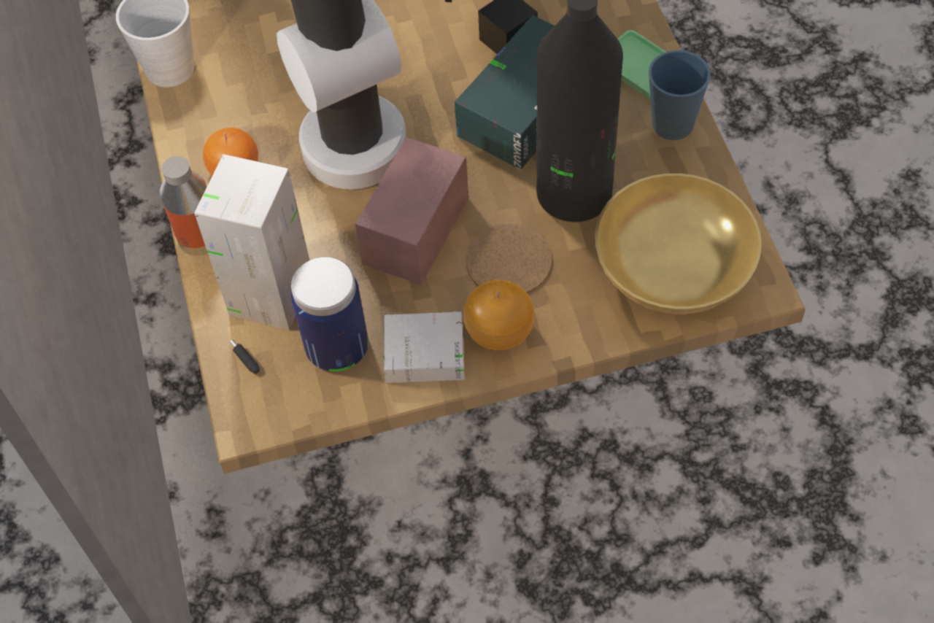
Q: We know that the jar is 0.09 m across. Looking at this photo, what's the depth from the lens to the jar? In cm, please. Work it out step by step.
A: Real span ≈ 9.0 cm, as given
Opposite edges: (297, 320), (362, 307)
Span in the image = √((362 - 297)² + (320 - 307)²) = 66 px
Focal length ≈ 1440 px
Distance = focal length · real span / span in the image = 1440 · 9.0 / 66 = 196.4 cm
